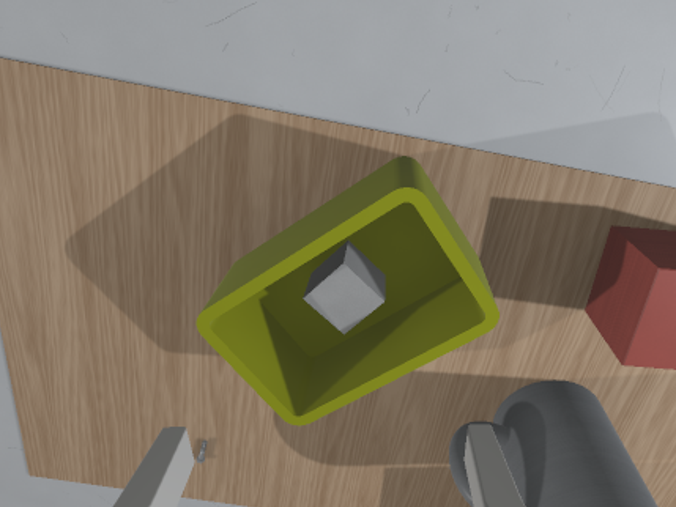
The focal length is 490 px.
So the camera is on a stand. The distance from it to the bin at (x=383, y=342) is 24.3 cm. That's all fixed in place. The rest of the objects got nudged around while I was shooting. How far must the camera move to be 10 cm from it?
14.3 cm

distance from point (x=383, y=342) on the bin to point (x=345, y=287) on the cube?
3.8 cm

